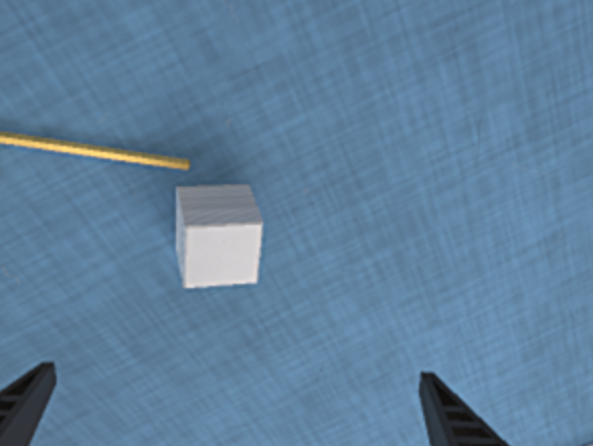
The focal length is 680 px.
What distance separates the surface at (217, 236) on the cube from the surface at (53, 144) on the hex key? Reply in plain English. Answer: Somewhere around 6.1 cm.
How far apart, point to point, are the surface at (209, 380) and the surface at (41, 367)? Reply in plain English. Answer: Approximately 16.3 cm.
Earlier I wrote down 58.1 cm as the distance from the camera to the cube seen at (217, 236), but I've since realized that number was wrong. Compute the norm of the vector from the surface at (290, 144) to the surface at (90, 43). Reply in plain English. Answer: Around 7.8 cm, point to point.
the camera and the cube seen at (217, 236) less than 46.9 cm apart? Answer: Yep
